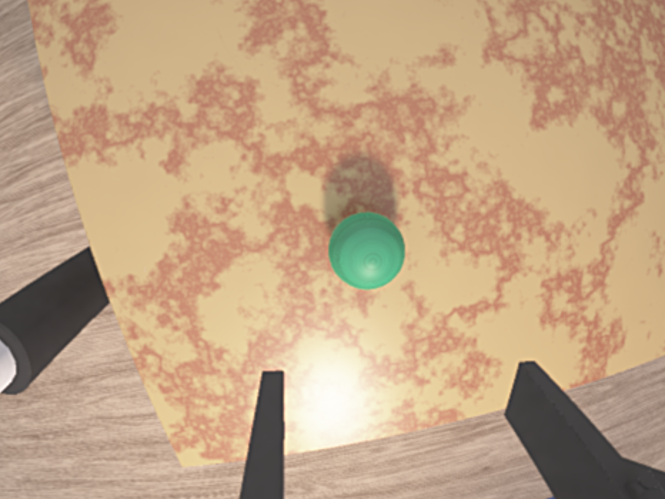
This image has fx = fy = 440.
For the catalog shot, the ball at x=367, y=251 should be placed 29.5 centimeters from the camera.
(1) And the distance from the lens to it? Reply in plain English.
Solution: About 28.9 centimeters.
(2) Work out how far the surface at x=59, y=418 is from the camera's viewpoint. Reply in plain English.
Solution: That's 114.2 centimeters.
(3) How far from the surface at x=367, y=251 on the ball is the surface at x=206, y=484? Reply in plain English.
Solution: Just about 129.2 centimeters.
